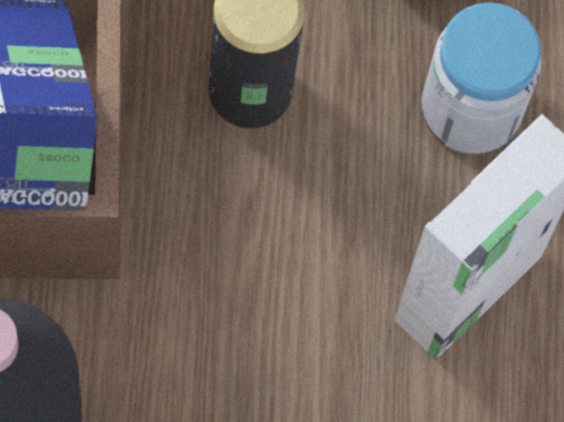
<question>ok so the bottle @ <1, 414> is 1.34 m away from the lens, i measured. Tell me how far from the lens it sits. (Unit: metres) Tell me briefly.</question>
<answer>The stated value is 1.34 m.</answer>
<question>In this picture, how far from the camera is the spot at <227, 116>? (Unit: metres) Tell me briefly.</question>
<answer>1.66 m.</answer>
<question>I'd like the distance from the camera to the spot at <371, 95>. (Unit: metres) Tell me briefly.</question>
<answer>1.69 m from the camera.</answer>
